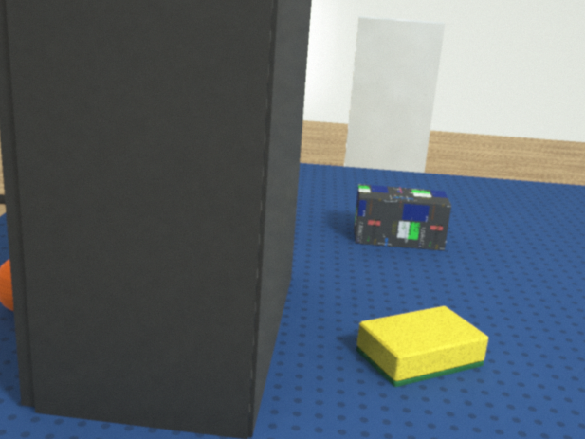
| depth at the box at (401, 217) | 99 centimeters |
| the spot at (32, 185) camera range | 52 centimeters |
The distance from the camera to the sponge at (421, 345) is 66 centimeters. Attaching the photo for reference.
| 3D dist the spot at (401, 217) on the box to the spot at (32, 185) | 58 centimeters |
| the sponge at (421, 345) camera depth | 66 centimeters |
